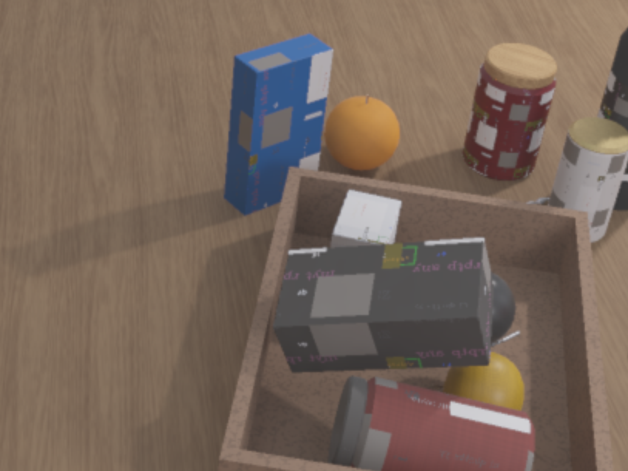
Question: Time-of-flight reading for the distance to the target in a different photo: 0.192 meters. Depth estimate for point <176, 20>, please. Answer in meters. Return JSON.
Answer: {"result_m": 1.62}

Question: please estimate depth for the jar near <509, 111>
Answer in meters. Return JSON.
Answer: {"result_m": 1.338}

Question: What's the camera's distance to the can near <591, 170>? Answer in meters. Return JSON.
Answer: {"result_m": 1.258}

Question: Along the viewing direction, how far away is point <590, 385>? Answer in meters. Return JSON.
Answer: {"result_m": 1.032}

